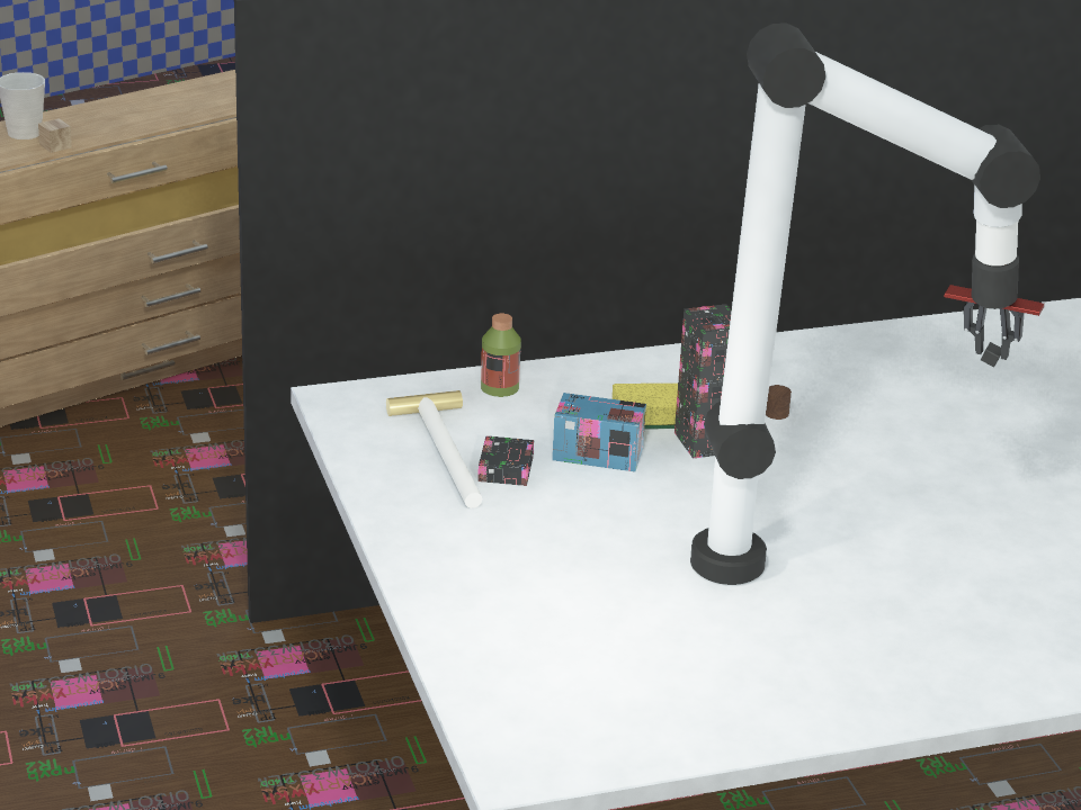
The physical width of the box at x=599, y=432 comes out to 0.13 m.
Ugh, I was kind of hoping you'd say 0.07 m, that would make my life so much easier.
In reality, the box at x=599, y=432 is 0.13 m wide.
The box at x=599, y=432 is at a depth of 3.4 m.
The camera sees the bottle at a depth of 3.56 m.
